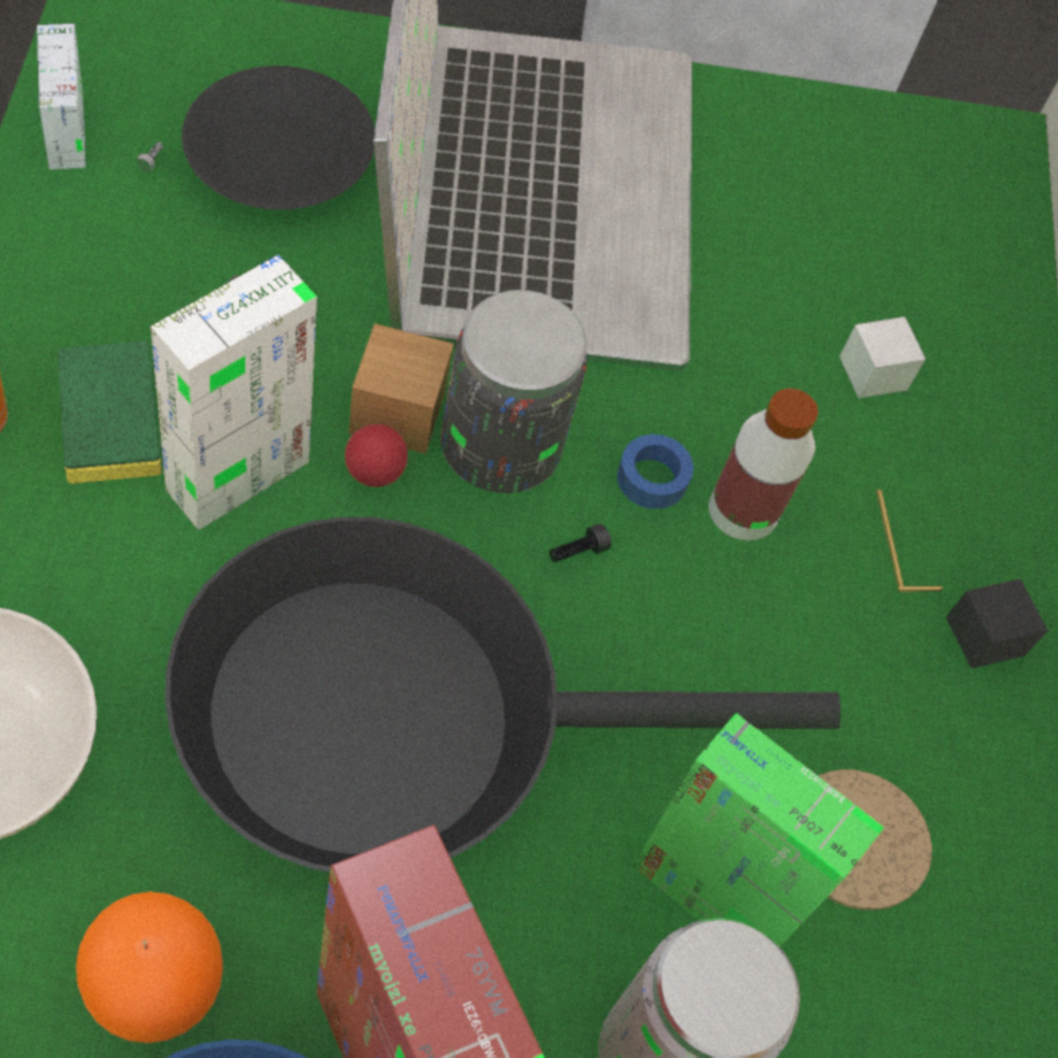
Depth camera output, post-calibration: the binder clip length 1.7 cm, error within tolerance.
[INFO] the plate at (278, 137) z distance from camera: 128.6 cm
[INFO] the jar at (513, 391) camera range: 102.9 cm
